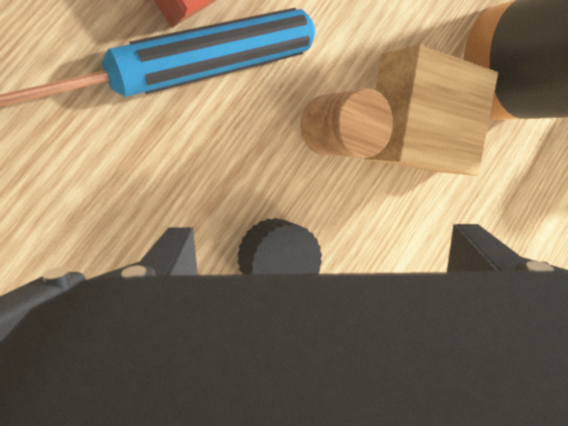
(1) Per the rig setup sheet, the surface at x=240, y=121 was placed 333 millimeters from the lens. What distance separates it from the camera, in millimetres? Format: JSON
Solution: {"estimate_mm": 333}
